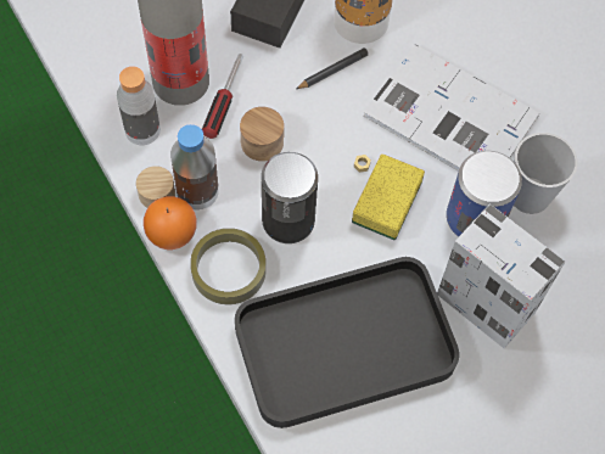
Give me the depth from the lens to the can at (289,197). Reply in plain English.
1.26 m, roughly.
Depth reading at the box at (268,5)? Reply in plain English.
I'd estimate 1.47 m.
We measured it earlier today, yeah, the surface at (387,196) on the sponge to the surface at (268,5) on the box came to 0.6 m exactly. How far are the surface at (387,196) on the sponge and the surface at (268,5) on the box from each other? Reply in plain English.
It's 0.6 m, as stated.
